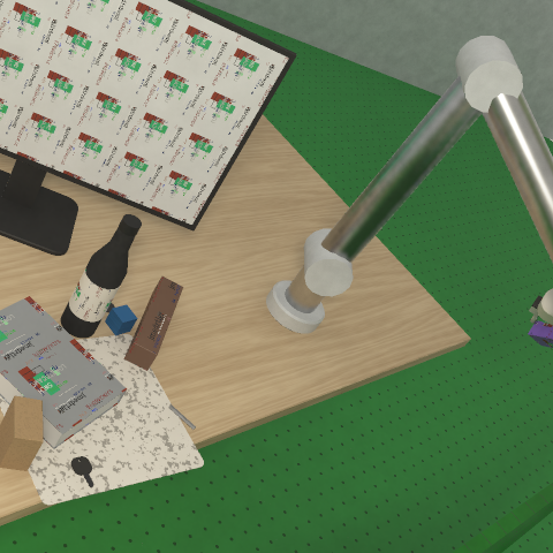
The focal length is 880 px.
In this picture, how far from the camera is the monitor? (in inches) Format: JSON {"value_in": 56}
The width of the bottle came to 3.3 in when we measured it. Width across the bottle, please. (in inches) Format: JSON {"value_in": 3.3}
